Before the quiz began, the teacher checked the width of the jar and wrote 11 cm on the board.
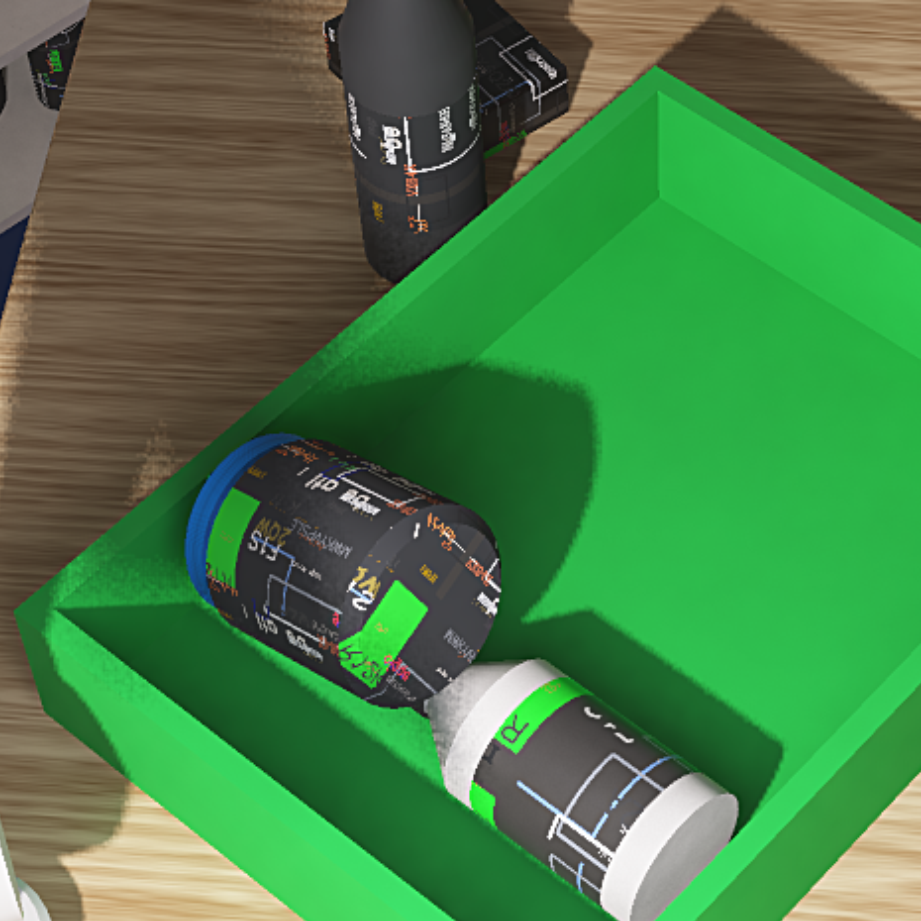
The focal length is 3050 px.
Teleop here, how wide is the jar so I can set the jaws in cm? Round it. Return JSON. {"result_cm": 11}
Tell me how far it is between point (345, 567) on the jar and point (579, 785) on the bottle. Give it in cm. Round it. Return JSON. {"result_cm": 17}
